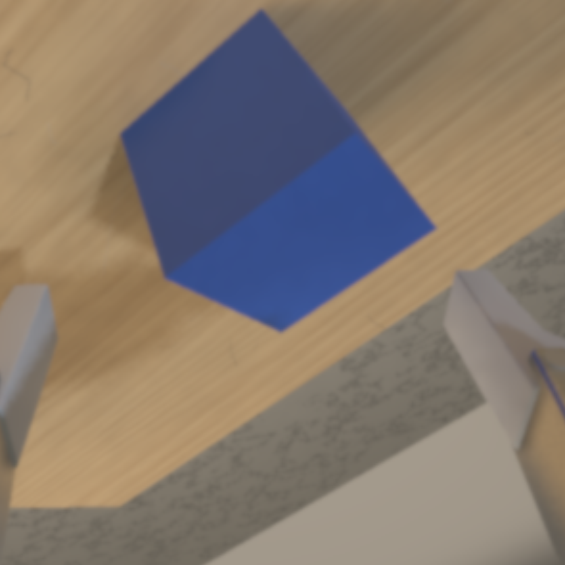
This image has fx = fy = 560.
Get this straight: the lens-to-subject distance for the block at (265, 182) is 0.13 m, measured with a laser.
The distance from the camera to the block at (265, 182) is 0.13 m.
